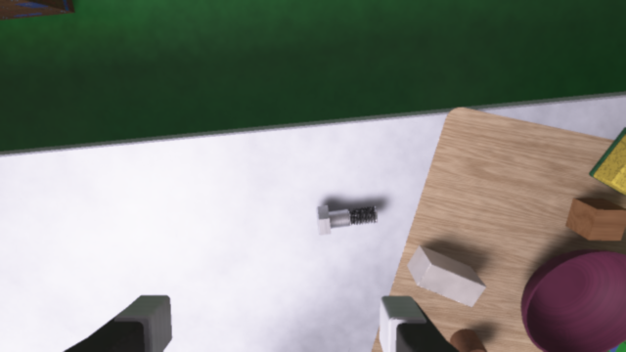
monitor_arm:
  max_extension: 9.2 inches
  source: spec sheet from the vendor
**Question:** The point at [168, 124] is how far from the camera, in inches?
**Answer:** 43.3 inches

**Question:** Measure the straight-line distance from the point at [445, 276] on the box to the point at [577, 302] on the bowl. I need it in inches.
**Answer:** 8.1 inches

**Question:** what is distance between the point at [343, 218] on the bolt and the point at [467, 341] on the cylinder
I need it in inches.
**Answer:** 9.2 inches

